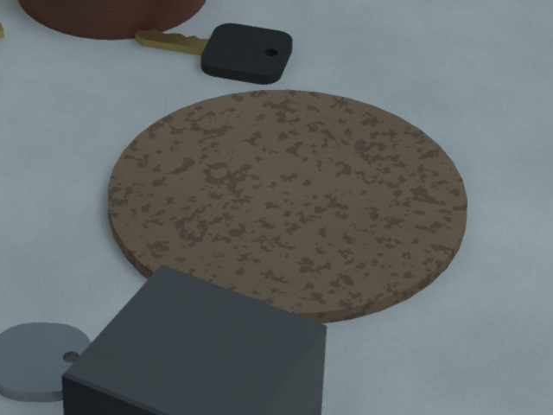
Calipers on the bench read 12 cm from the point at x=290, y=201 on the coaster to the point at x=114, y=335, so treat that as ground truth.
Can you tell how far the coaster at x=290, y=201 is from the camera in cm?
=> That's 56.2 cm.
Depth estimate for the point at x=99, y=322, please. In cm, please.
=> 52.5 cm.
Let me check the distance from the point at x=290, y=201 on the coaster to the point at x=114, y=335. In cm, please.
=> It comes to 12 cm.
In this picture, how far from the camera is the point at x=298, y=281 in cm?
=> That's 53.4 cm.
